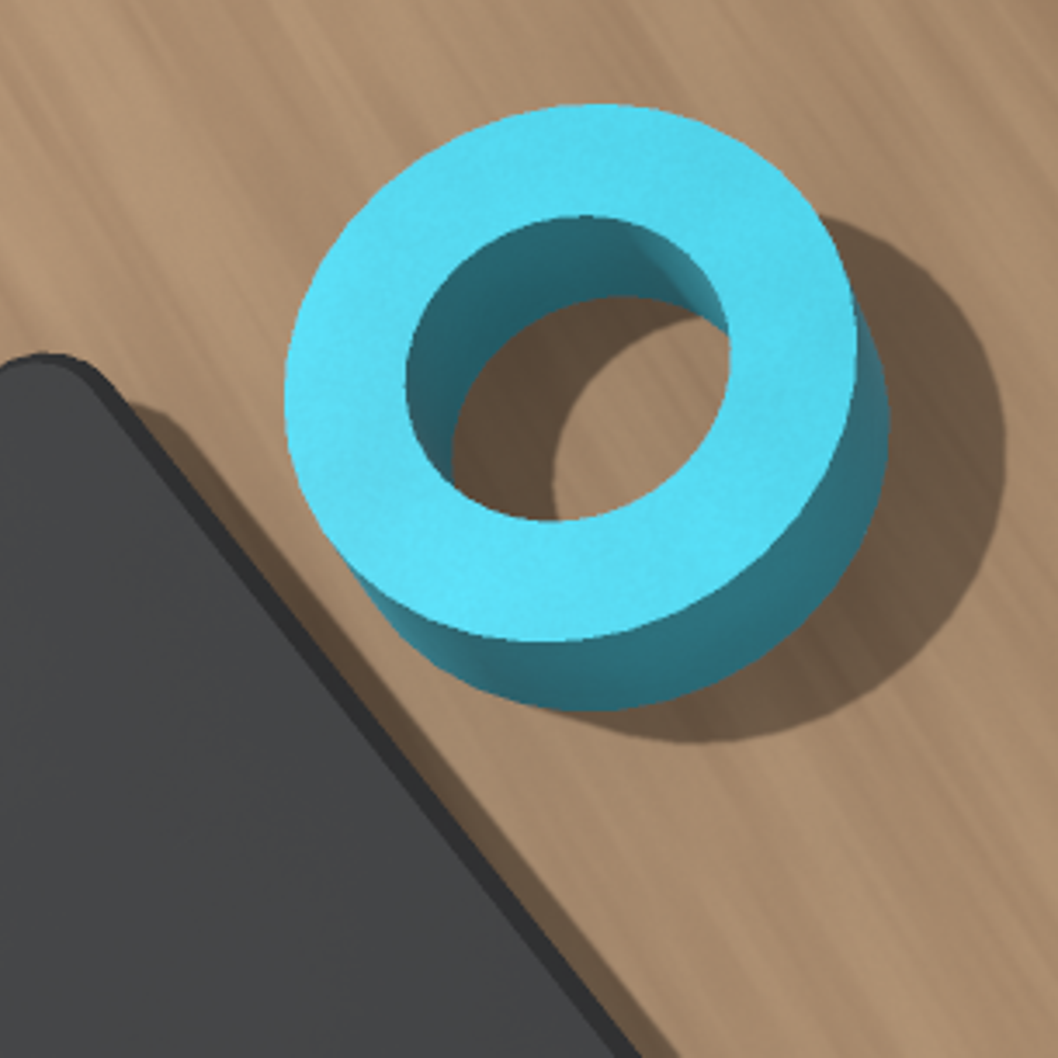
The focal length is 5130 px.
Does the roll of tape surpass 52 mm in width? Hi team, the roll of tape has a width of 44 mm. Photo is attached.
No.
